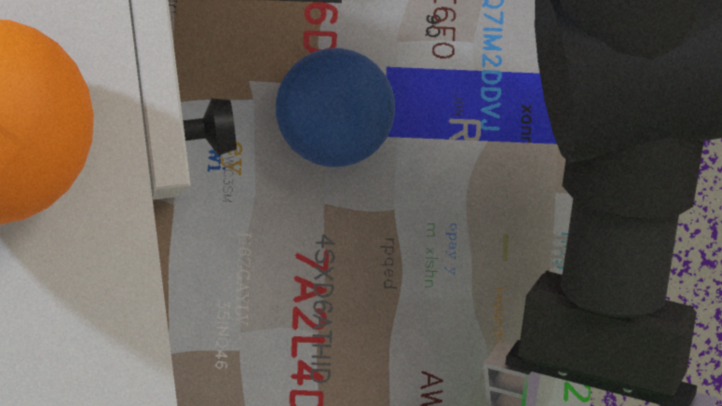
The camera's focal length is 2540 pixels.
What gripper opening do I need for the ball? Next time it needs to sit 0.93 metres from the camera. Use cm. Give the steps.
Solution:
Depth ~ 140.5 cm
Edge pixels: (276, 107), (394, 107)
Span in pixels = 394 - 276 = 118 px
Physical span = depth * span in pixels / focal length = 140.5 * 118 / 2540 = 6.5 cm
